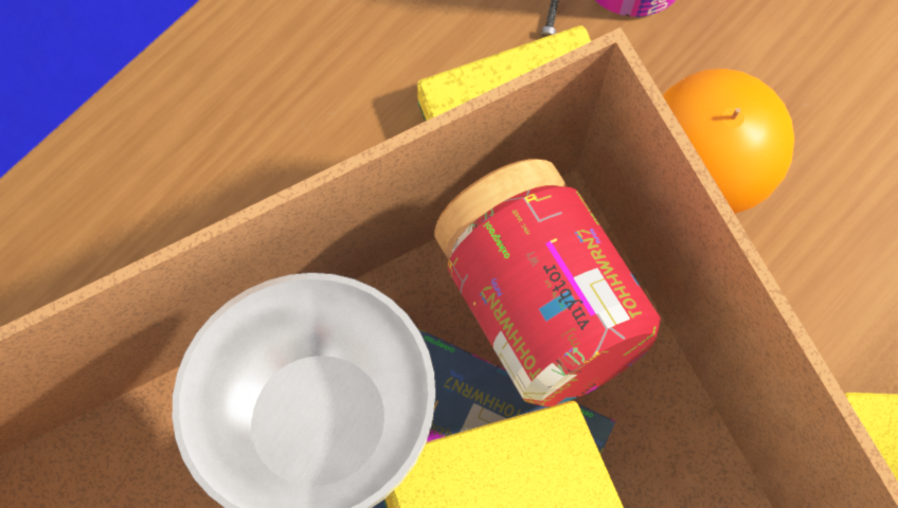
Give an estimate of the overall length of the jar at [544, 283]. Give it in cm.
10.8
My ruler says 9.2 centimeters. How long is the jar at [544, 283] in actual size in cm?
9.2
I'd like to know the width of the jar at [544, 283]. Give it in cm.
5.9
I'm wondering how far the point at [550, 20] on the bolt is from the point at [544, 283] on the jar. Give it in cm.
21.1
